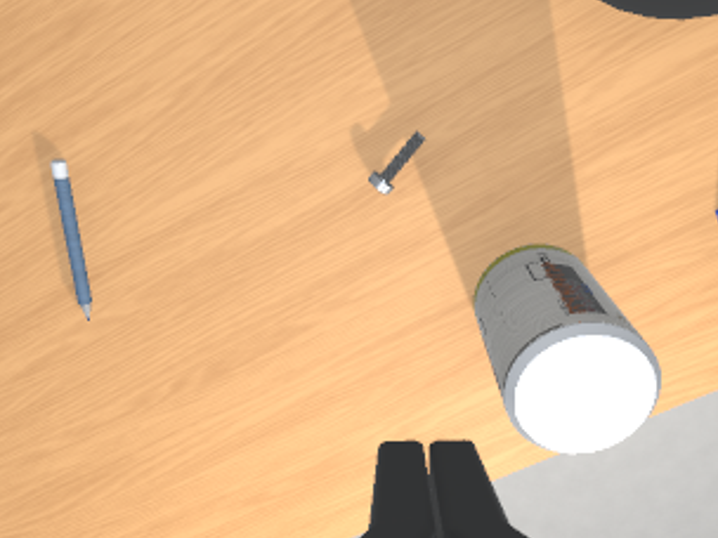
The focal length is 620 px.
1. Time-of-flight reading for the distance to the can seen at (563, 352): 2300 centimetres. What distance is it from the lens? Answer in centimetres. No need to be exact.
Roughly 28 centimetres. The 2300 centimetres figure must have the wrong number or unit.
